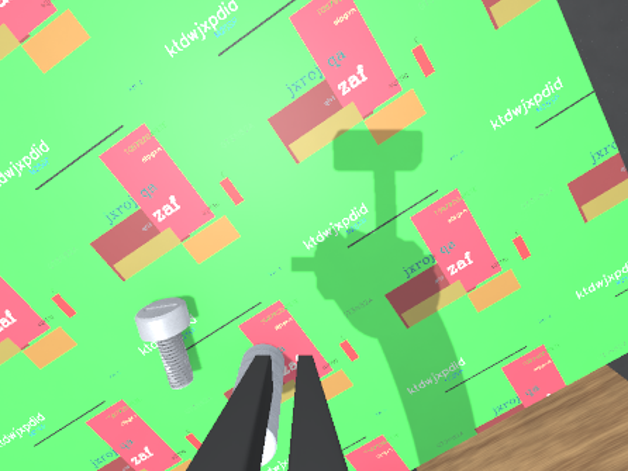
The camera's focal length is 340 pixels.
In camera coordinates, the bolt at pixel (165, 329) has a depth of 26.4 cm.
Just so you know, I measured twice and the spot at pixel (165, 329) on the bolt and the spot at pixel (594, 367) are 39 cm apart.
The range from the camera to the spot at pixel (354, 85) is 25.3 cm.
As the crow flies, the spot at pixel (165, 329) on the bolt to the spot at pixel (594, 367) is 39 cm.
